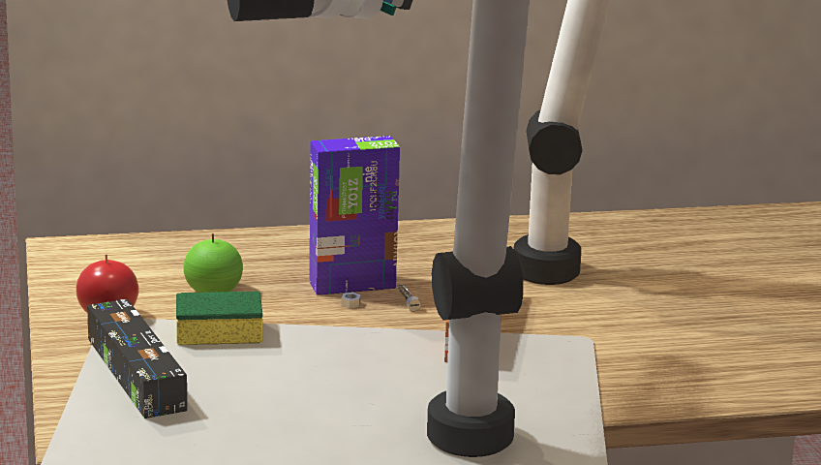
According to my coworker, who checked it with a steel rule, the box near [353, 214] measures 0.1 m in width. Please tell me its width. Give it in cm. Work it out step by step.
True size = 10.0 cm (your figure)
No estimate is needed, so the answer is 10.0 cm.
